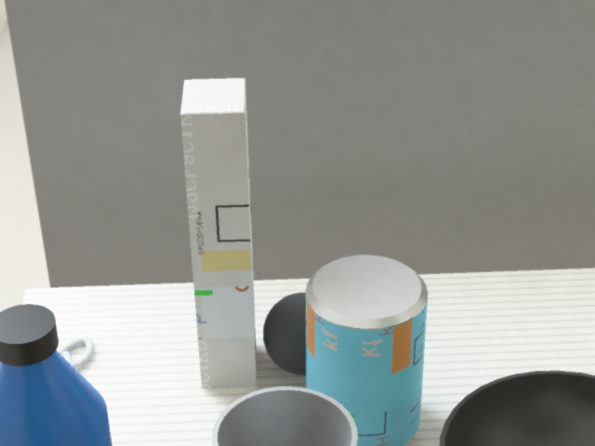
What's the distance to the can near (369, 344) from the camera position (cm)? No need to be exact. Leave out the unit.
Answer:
67
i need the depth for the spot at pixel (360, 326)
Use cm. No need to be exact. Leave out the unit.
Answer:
66
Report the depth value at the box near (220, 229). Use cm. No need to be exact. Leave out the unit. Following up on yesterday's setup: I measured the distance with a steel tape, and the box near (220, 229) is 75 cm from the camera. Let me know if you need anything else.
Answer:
75
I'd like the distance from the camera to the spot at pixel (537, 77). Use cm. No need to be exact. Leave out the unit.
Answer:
100
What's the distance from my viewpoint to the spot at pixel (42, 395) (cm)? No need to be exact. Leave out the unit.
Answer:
56
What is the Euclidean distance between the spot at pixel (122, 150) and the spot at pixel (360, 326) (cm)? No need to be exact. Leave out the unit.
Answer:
40
